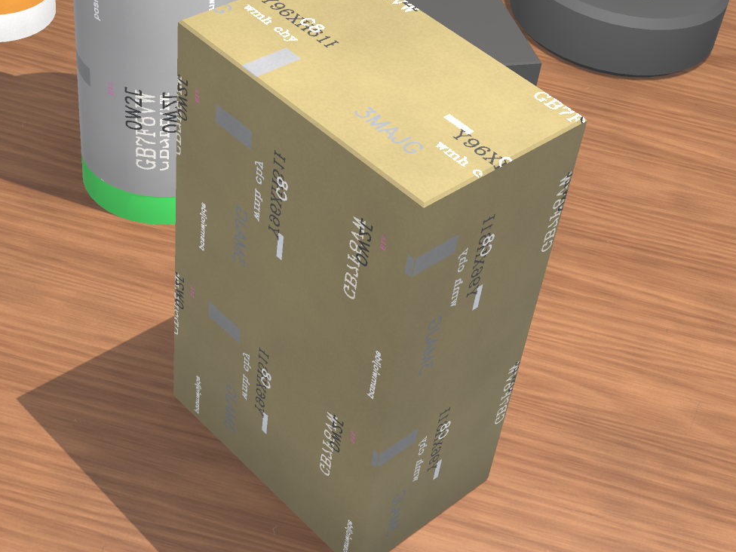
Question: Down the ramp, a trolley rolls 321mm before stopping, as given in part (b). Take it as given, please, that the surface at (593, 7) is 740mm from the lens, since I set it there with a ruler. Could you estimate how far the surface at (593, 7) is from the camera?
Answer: 740mm

